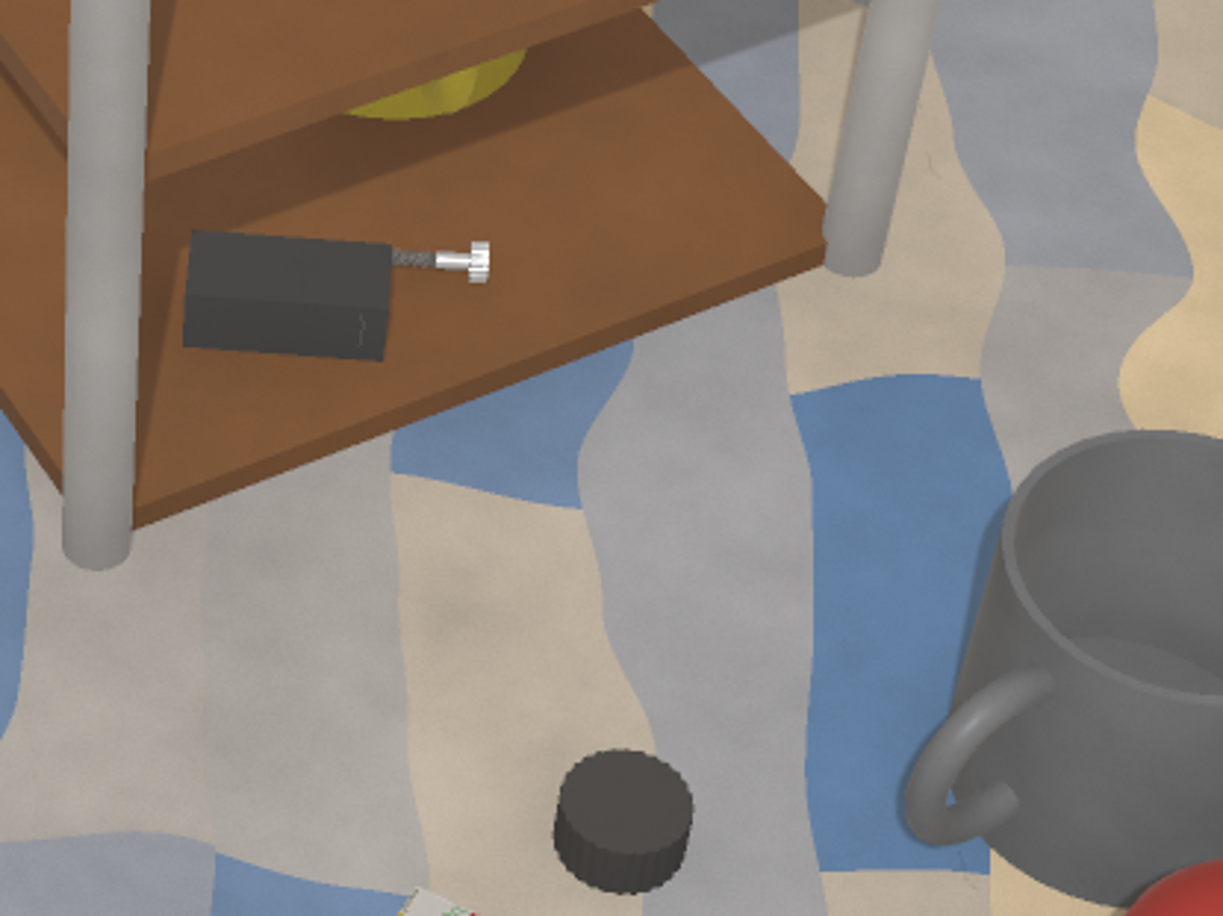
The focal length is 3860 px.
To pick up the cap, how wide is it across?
32 mm.
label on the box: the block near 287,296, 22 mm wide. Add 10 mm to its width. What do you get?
32 mm.
